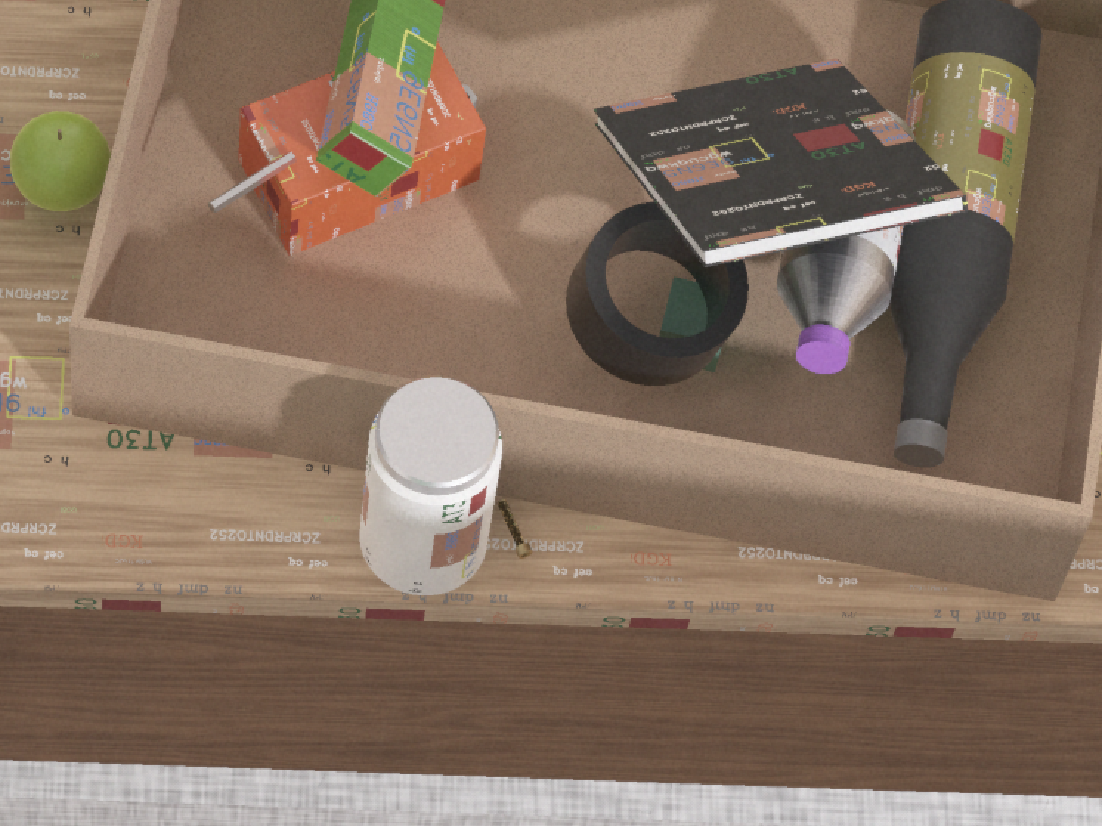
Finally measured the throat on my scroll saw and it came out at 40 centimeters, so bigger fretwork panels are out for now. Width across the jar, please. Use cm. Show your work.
Distance from the camera ≈ 259.1 cm
Edge pixels: (366, 477), (493, 493)
Span in pixels = sqrt((493 - 366)^2 + (493 - 477)^2) = 128 px
Focal length ≈ 4520 px
Actual span = distance from the camera * span in pixels / focal length = 259.1 * 128 / 4520 = 7.3 cm
